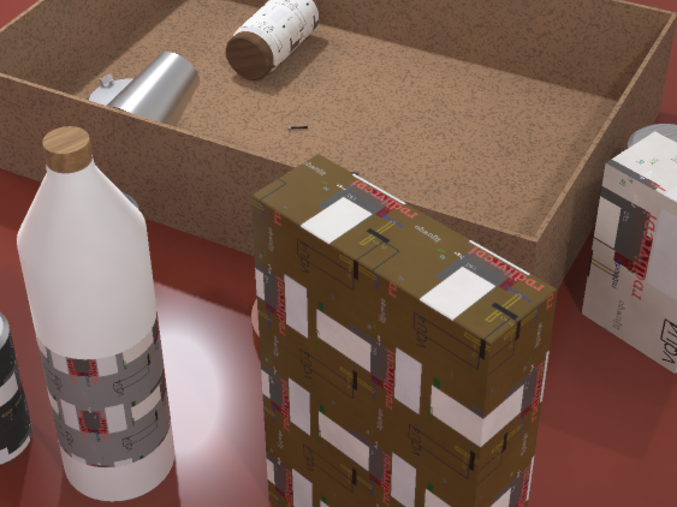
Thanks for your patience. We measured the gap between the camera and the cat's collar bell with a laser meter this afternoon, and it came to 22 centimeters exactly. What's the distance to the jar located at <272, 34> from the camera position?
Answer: roughly 140.7 centimeters
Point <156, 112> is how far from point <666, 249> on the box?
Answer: roughly 50.8 centimeters
